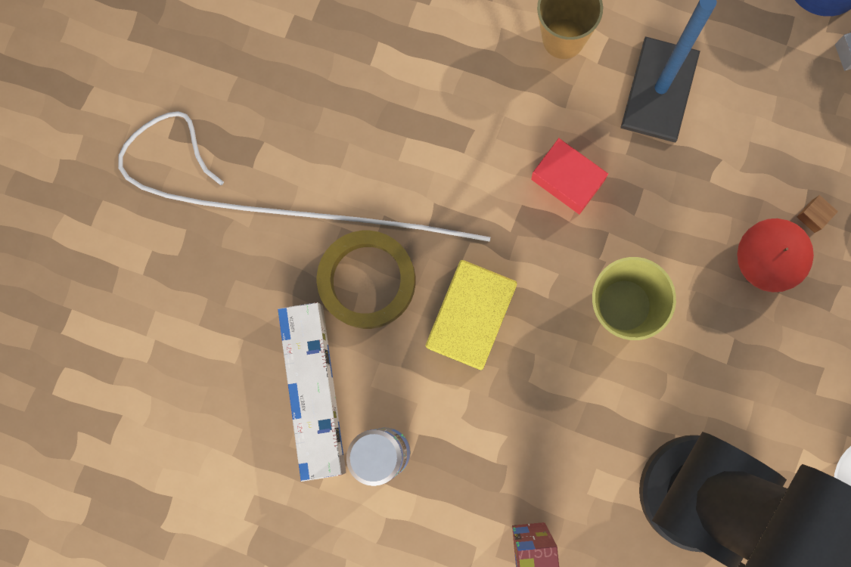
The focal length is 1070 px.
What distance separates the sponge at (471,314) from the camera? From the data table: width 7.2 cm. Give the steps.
True span: about 7.2 cm, as given
Edge pixels: (443, 303), (499, 326)
Apparent span = sqrt((499 - 443)^2 + (326 - 303)^2) = 61 px
Depth = focal length * true span / apparent span = 1070 * 7.2 / 61 = 126.3 cm
